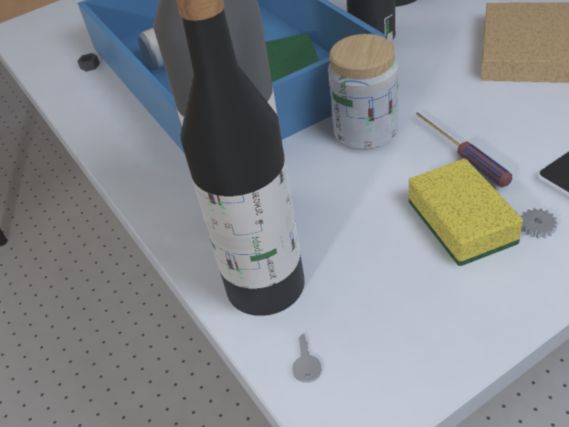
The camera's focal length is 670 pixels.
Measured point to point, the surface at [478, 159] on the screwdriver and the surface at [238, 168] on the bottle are 31.7 cm apart.
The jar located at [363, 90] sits 69.8 cm from the camera.
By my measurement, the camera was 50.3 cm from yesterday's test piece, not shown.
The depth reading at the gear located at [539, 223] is 63.7 cm.
